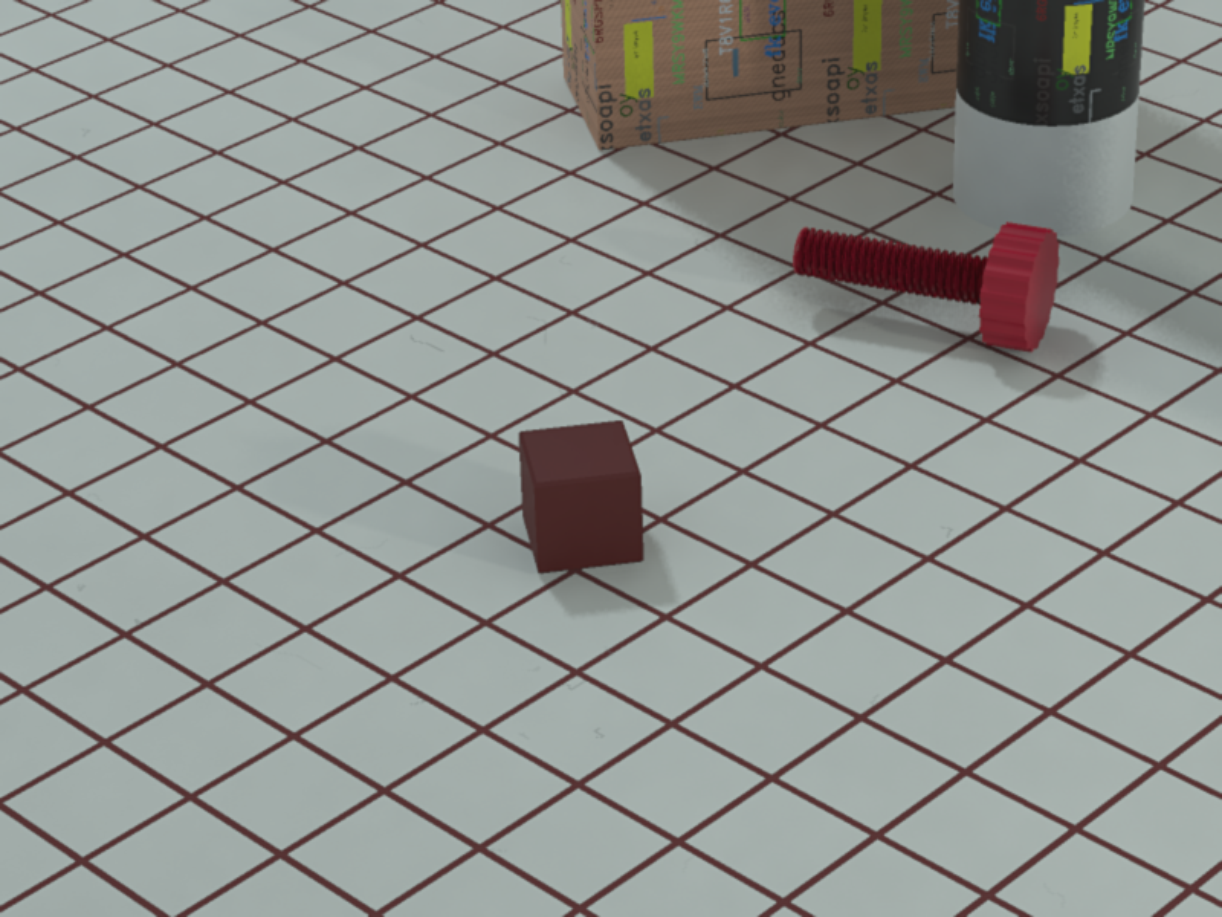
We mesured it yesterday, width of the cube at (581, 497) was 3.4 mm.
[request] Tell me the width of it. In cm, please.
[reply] Roughly 3.4cm. The 3.4 mm figure must have the wrong number or unit.
